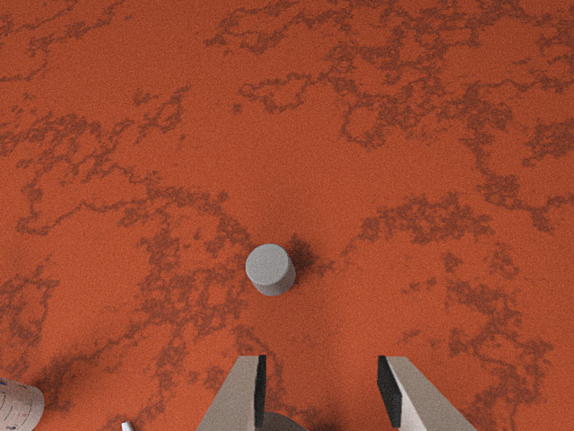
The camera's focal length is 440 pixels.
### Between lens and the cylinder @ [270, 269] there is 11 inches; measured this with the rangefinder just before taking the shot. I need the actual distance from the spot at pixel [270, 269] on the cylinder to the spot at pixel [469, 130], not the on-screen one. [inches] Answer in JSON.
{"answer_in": 7.2}

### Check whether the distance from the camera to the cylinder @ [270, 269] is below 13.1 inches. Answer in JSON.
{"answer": true}

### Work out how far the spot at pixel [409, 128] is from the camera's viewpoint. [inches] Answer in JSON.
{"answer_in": 13.5}

